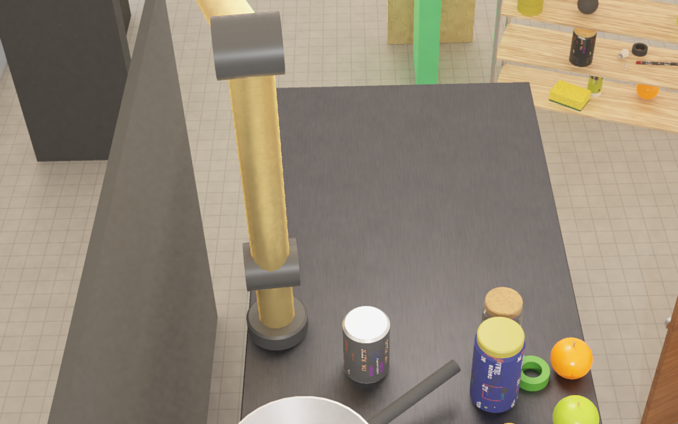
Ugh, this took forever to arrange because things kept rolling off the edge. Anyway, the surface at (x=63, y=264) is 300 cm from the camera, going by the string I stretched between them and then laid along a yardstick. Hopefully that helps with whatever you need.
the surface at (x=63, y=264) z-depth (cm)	300
